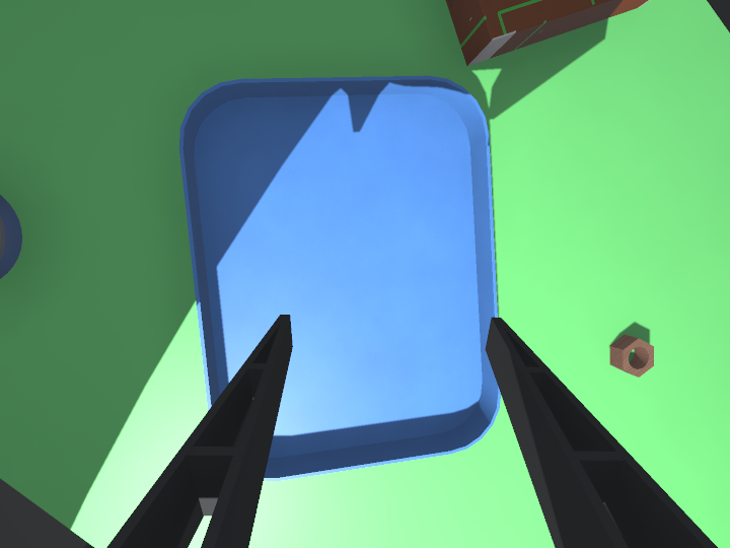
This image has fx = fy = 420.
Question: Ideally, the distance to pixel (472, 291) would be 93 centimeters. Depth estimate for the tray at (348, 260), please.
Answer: about 27.9 centimeters

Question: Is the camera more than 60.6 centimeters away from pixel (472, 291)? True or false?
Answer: false

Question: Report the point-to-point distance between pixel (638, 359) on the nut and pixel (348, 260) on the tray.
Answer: about 23.4 centimeters

